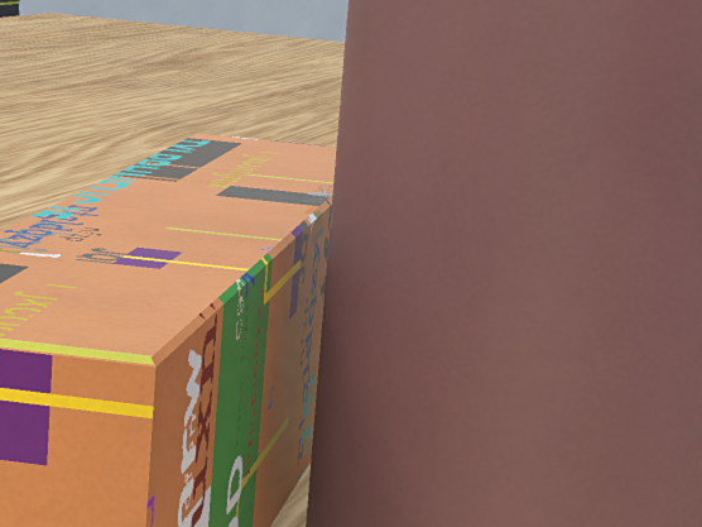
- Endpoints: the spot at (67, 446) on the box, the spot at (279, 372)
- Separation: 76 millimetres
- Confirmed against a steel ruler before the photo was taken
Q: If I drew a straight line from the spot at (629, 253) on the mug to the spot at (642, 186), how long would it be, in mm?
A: 8 millimetres
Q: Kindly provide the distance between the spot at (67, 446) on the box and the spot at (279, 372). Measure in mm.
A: 76 millimetres
